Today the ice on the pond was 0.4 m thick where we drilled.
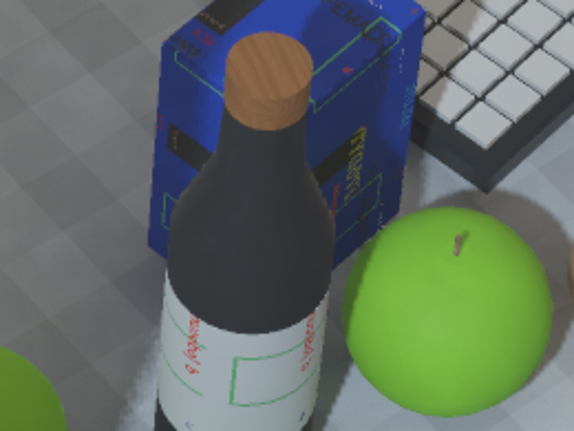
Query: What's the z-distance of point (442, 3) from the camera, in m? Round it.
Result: 1.9 m
